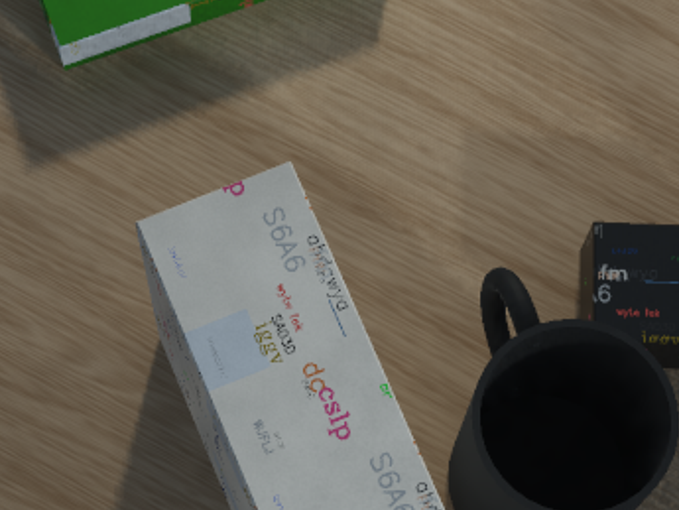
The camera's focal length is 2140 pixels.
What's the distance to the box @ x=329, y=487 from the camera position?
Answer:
~72.5 centimetres.
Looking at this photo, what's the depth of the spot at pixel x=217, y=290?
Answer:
~74.4 centimetres.
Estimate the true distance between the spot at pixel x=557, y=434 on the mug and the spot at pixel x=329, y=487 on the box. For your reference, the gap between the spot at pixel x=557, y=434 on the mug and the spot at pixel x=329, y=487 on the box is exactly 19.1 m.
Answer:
I think there's been a mix-up: it looks like 19.1 centimetres, not 19.1 m.
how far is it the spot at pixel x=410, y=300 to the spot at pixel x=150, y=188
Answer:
~12.2 centimetres.
